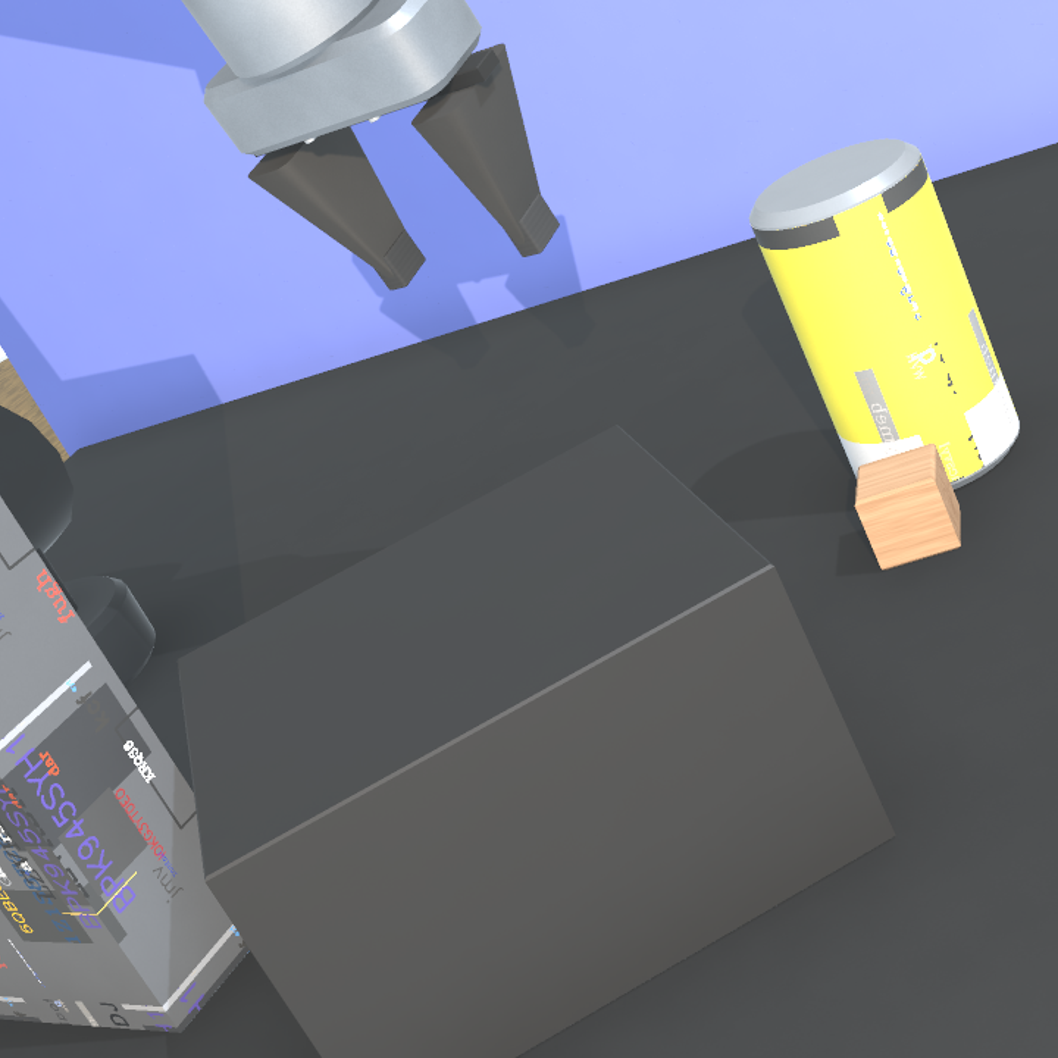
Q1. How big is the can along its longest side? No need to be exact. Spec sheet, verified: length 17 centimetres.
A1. 17 centimetres.

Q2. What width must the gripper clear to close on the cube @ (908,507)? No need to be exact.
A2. About 4 centimetres.

